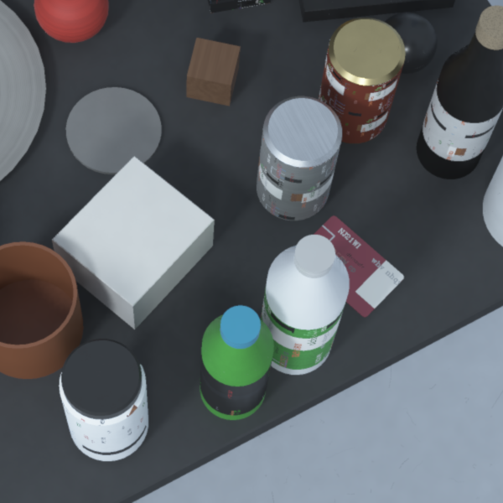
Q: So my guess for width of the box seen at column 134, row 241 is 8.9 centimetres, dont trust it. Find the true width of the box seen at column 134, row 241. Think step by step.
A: Distance from the camera ≈ 126.9 cm
Edges: (87, 290), (179, 192)
Size in the image = √((179 − 87)² + (290 − 192)²) = 134 px
Focal length ≈ 1480 px
True size = distance from the camera × size in the image ÷ focal length = 126.9 × 134 ÷ 1480 = 11.5 cm
